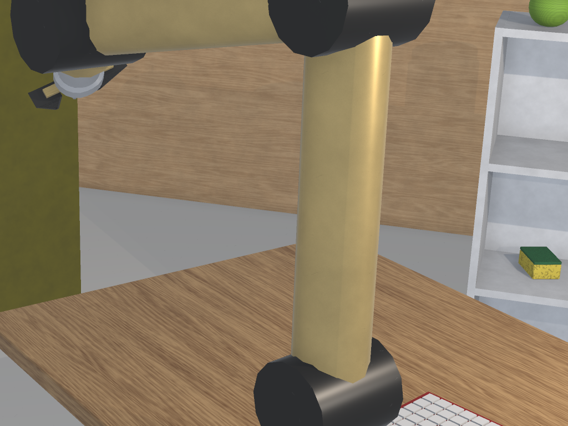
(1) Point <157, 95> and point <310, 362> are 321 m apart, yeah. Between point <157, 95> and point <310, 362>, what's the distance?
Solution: 321 m can't be right. It looks like about 321 cm.
